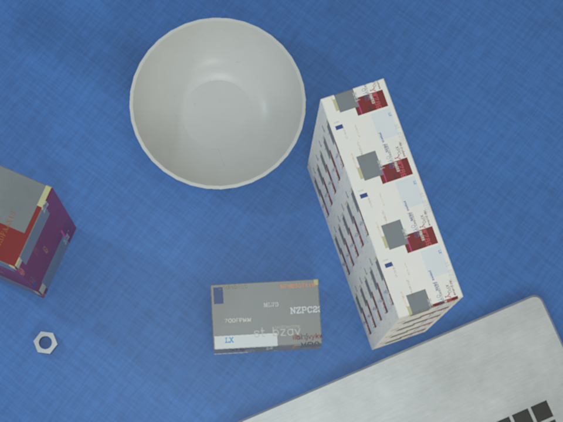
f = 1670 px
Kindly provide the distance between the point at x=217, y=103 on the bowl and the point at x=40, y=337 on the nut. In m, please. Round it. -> About 0.3 meters, straight-line.
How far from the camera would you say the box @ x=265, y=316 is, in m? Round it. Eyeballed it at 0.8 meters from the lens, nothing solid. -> Estimated at 1.5 meters.
